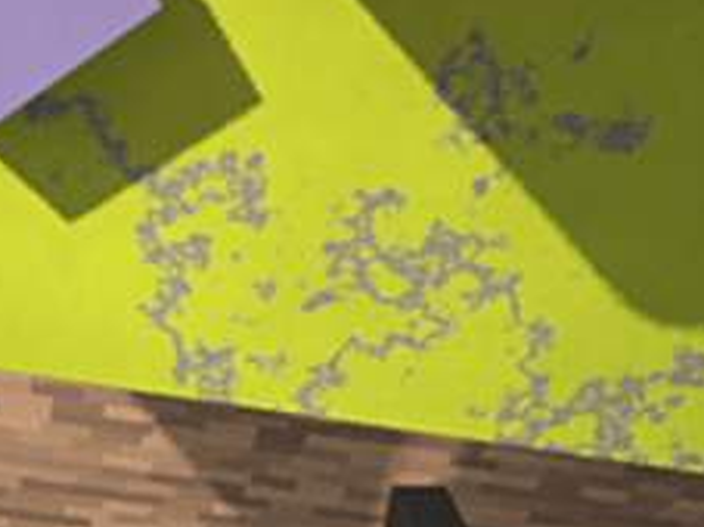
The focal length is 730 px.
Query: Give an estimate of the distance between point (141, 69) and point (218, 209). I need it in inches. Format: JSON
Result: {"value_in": 1.9}
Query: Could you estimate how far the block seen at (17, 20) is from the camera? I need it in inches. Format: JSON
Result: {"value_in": 6.6}
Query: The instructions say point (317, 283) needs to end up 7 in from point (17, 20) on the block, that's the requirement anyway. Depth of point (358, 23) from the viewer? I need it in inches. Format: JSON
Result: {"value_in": 8.4}
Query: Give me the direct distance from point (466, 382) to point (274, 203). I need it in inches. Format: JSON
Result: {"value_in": 4}
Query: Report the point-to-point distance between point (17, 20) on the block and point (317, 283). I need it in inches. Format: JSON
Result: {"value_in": 4.9}
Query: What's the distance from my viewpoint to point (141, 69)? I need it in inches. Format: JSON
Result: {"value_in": 8}
